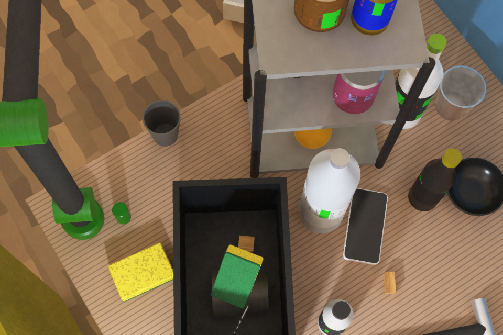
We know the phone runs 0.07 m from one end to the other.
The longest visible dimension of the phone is 0.07 m.
